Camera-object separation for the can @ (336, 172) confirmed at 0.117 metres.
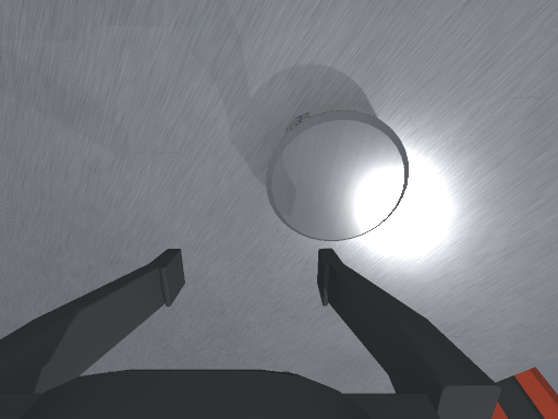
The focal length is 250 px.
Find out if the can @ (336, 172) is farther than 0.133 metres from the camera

no

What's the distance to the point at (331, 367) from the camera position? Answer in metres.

0.249 metres

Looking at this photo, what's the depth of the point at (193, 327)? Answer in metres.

0.231 metres

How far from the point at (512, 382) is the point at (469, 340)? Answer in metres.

1.53 metres

